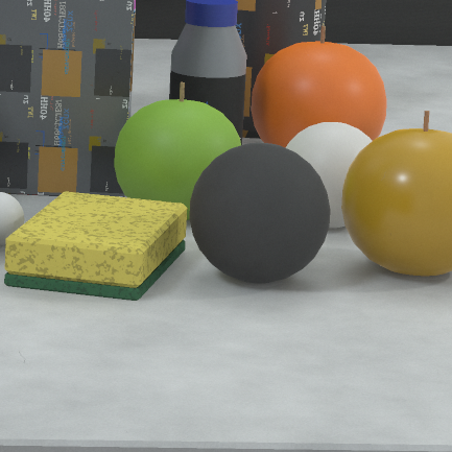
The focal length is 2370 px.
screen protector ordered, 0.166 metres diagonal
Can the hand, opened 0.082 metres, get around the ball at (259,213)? yes
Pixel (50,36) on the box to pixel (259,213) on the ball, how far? around 0.225 metres
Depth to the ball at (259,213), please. around 1.12 metres
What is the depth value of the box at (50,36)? around 1.302 metres
